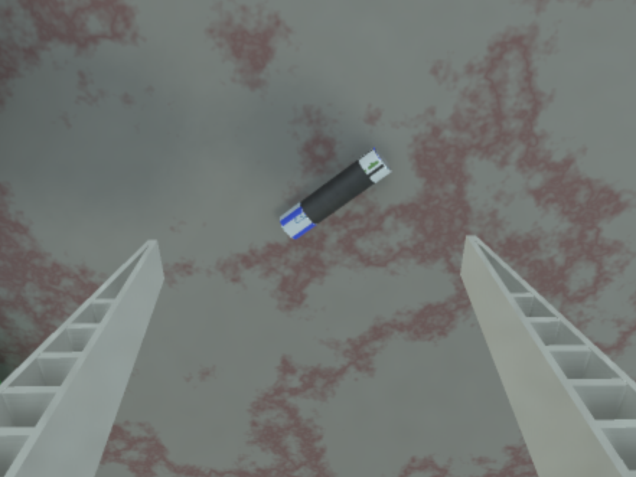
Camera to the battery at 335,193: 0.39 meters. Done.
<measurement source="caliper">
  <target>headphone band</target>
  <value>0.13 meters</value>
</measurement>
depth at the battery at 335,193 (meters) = 0.39
